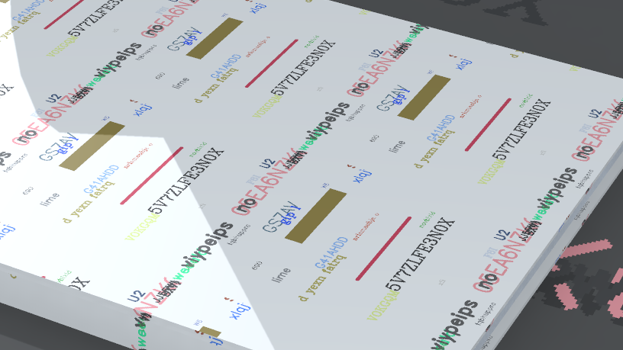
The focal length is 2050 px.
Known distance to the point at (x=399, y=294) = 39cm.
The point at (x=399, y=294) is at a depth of 39cm.
